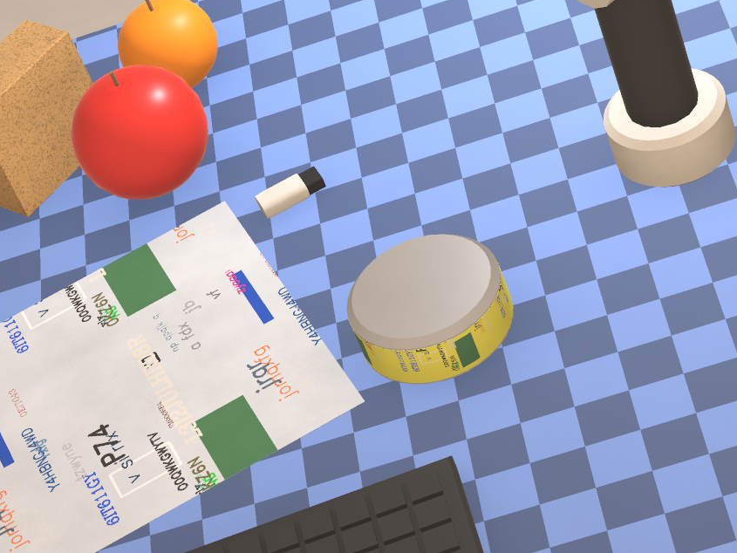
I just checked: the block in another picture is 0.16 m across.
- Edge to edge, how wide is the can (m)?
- Roughly 0.08 m.
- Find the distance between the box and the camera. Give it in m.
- Estimated at 1.5 m.
